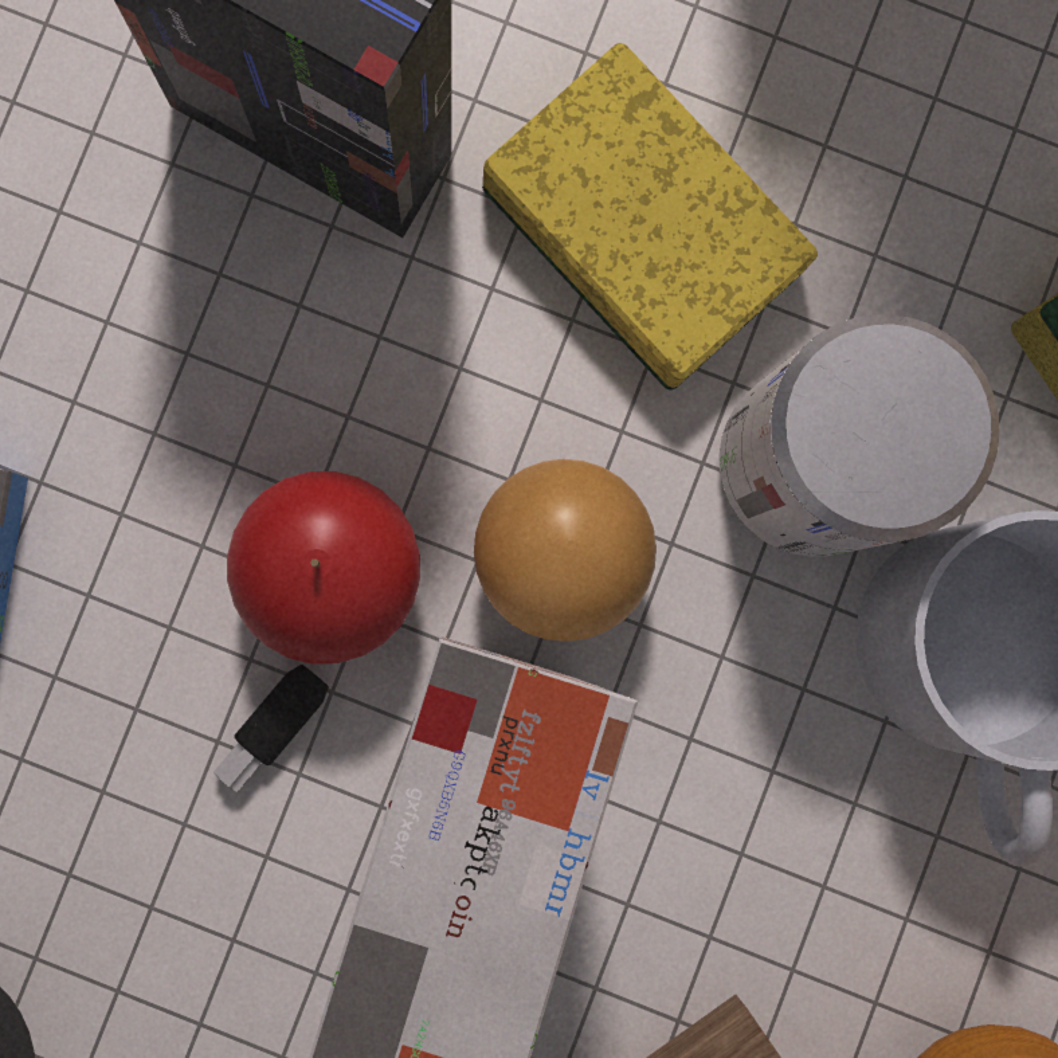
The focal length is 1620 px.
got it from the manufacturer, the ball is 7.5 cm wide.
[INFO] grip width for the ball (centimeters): 7.5
